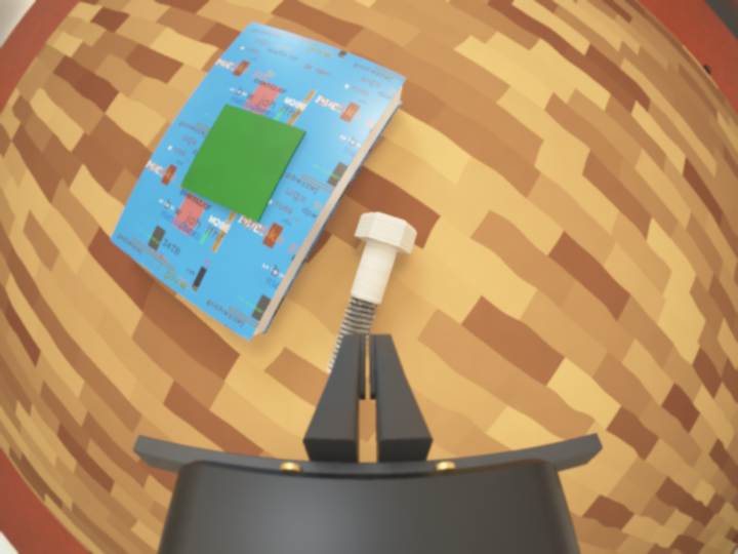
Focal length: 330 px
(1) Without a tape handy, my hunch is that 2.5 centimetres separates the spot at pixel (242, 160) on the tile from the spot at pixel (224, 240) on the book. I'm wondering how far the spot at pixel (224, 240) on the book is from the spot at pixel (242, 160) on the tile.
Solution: About 5 centimetres
